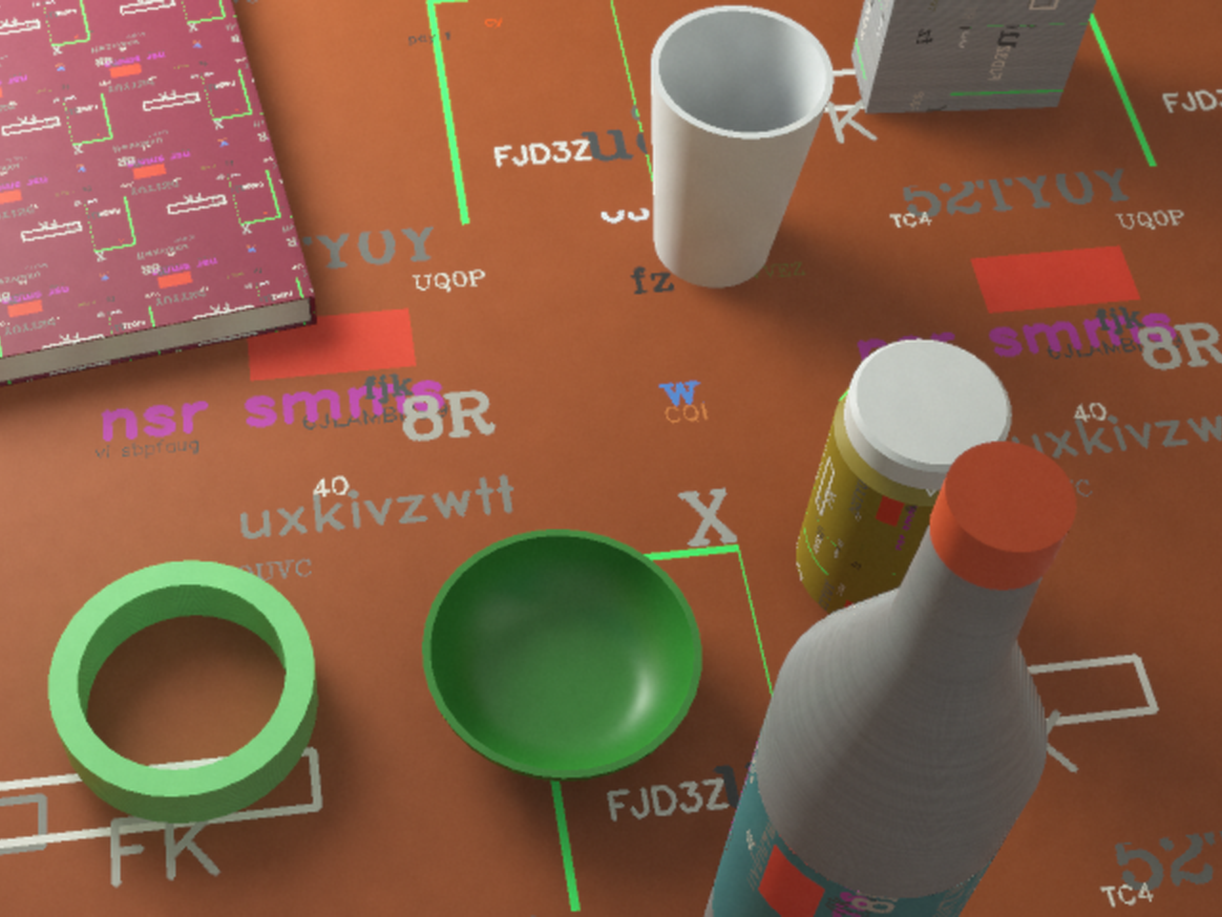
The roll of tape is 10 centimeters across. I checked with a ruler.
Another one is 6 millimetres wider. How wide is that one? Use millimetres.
106 millimetres
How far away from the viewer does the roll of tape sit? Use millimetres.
roughly 790 millimetres
